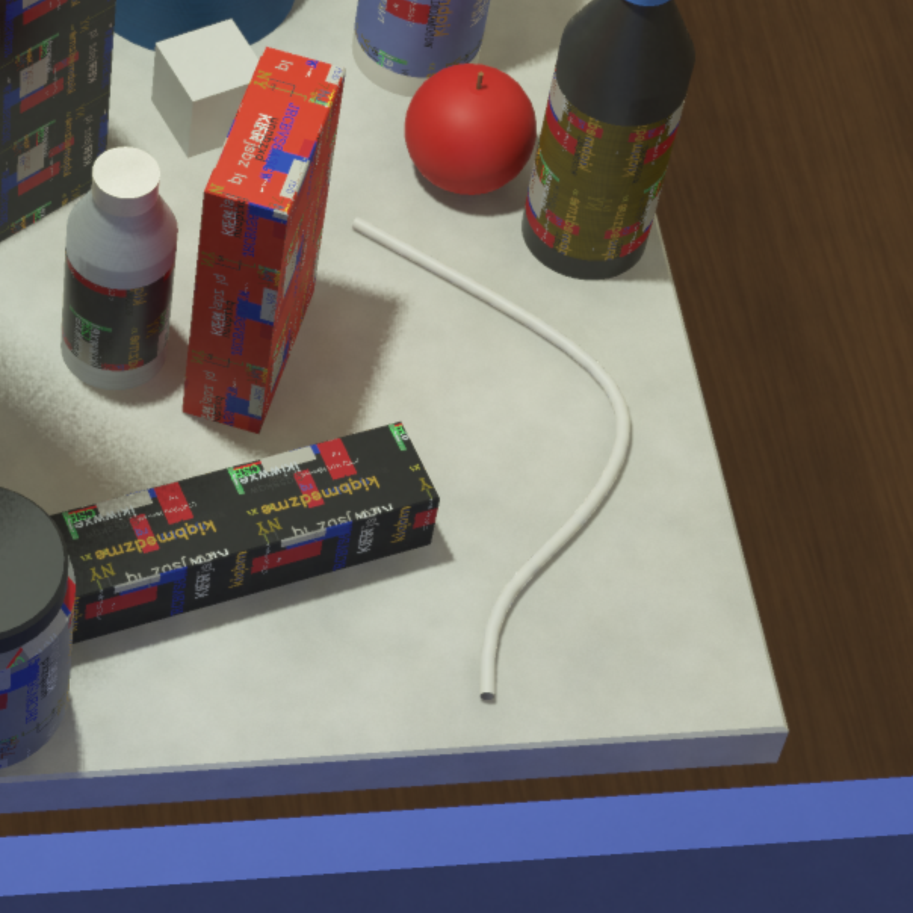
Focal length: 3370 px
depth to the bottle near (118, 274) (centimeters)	151
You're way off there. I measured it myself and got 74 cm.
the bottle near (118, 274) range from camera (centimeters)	74
